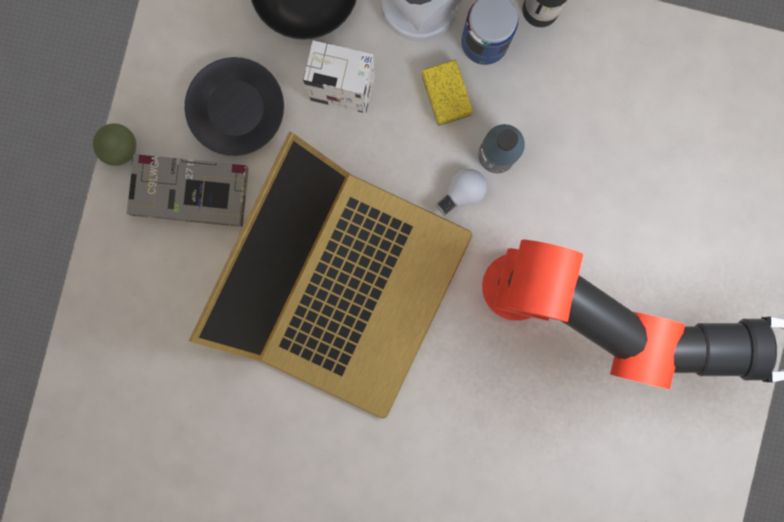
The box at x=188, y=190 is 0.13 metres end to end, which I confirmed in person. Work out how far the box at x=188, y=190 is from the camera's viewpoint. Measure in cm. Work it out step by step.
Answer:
True size ≈ 13.0 cm (your figure)
Endpoints: (130, 184), (245, 196)
Size in pixels = √((245 - 130)² + (196 - 184)²) = 116 px
Focal length ≈ 1080 px
Depth = focal length × true size / size in pixels = 1080 × 13.0 / 116 = 121.0 cm
